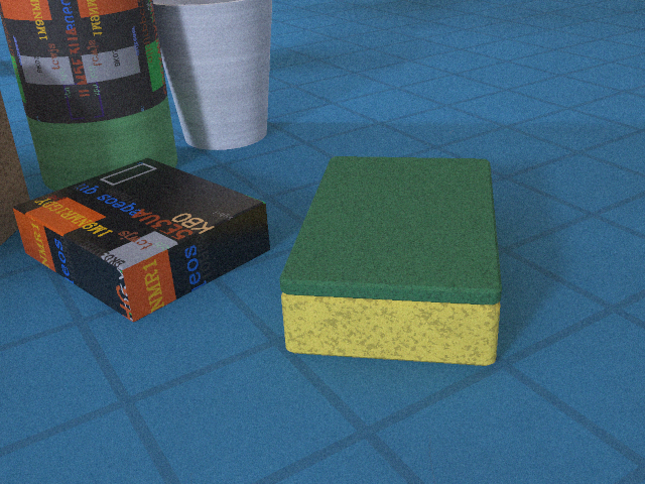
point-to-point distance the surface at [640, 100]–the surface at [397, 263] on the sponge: 315 millimetres.
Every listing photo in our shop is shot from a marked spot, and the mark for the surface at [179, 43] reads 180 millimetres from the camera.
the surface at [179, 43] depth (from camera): 180 millimetres.
